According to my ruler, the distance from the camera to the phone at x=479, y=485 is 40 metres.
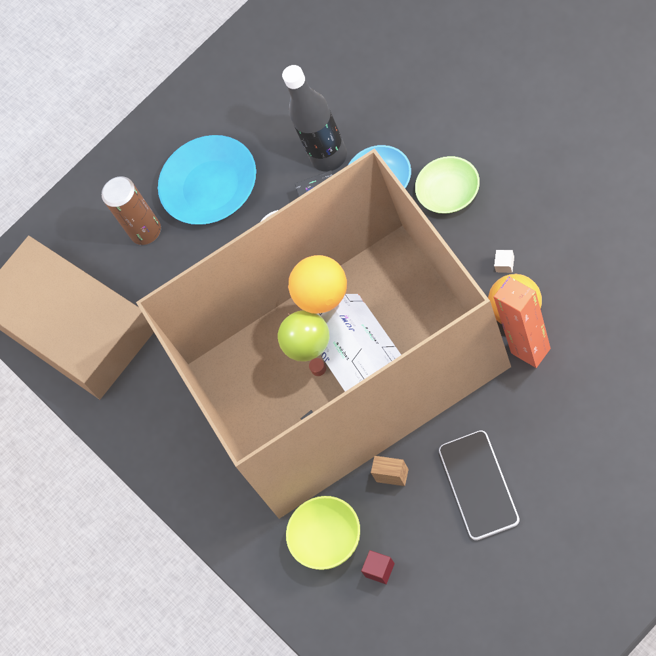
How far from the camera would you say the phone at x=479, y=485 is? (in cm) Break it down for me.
40 metres can't be right, so I'll go by the picture.
Actual span ≈ 7.1 cm
Opposite edges: (454, 494), (502, 476)
Span in pixels = √((502 − 454)² + (494 − 476)²) = 51 px
Focal length ≈ 1560 px
Distance = focal length × actual span / span in pixels = 1560 × 7.1 / 51 = 217.2 cm
